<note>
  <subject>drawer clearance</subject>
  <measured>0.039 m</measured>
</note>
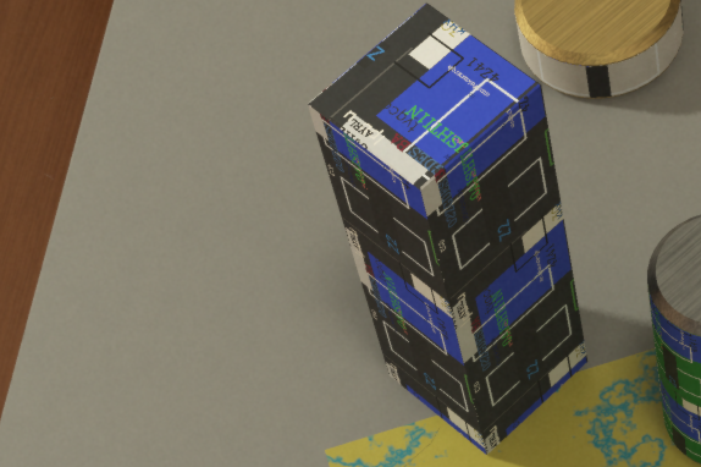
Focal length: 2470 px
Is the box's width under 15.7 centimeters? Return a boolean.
true

